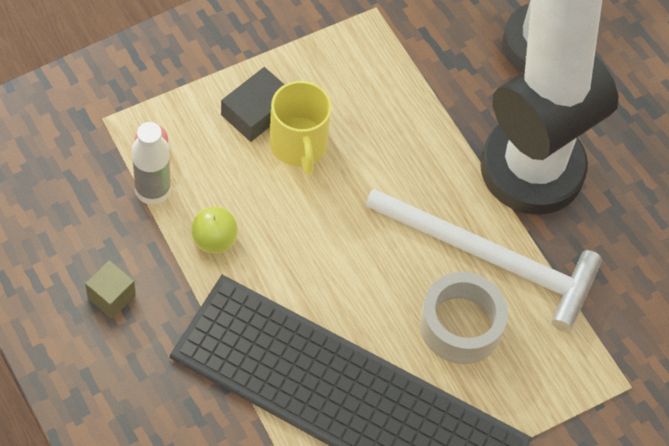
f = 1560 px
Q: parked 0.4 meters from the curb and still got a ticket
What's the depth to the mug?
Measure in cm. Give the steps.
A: True size ≈ 11.5 cm
Endpoints: (294, 165), (304, 81)
Size in pixels = √((304 - 294)² + (165 - 81)²) = 85 px
Distance from the camera = focal length × true size / size in pixels = 1560 × 11.5 / 85 = 211.1 cm
